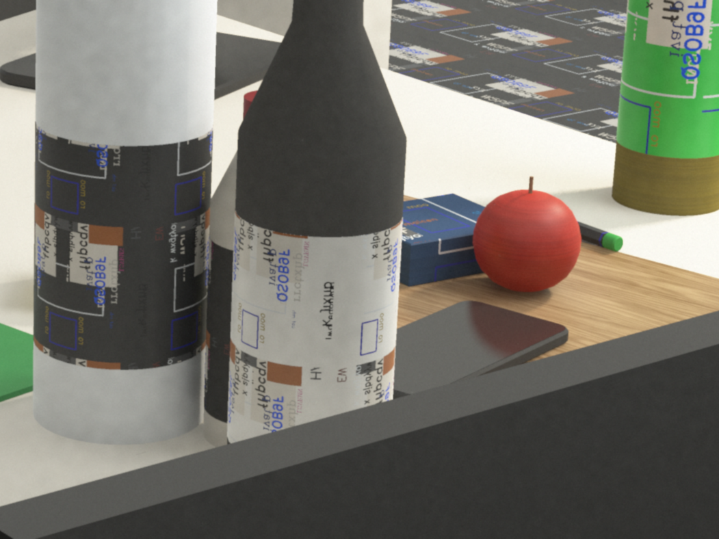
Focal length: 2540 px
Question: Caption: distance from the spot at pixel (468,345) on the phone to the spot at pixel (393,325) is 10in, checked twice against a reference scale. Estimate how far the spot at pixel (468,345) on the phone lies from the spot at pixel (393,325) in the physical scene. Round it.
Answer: I get 10in.

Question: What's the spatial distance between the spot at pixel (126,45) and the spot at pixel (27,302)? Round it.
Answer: 12in

